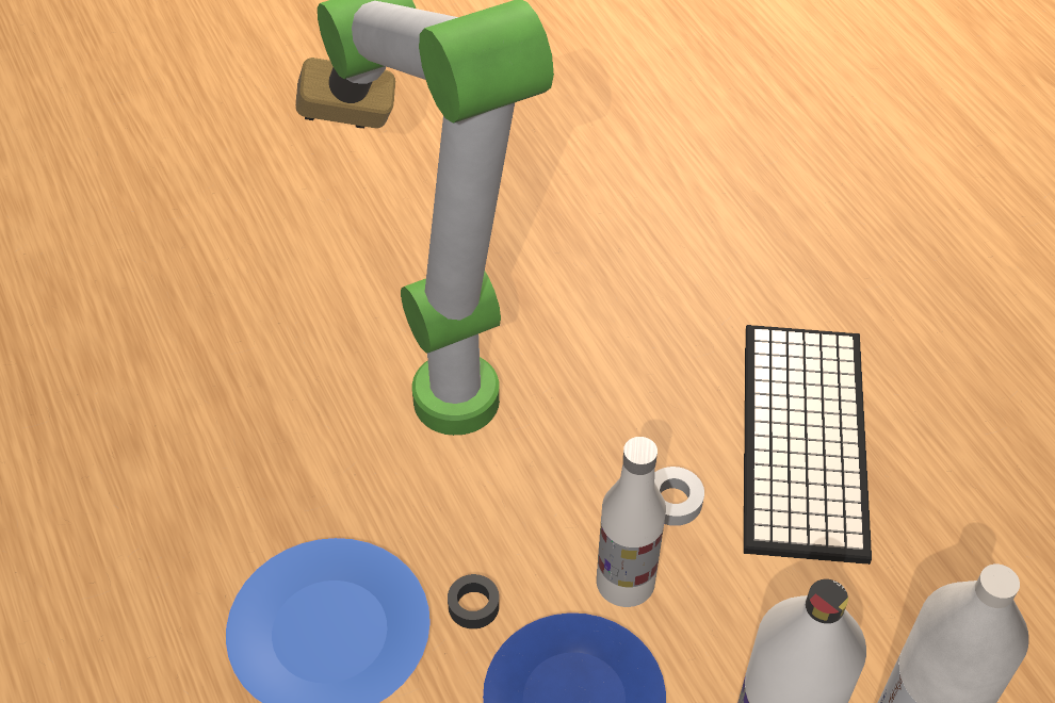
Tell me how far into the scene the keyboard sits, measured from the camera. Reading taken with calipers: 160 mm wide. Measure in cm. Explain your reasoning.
True size = 16.0 cm (as stated)
Opposite edges: (744, 444), (864, 445)
Size in pixels = √((864 − 744)² + (445 − 444)²) = 120 px
Focal length ≈ 1410 px
Depth = focal length × true size / size in pixels = 1410 × 16.0 / 120 = 188.0 cm
